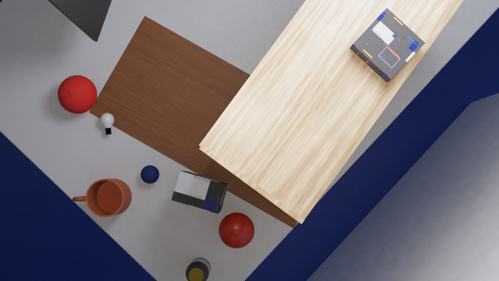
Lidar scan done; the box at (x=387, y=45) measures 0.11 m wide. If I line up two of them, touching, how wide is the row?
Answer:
0.22 m
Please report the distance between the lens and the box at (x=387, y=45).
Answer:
roughly 1.521 m
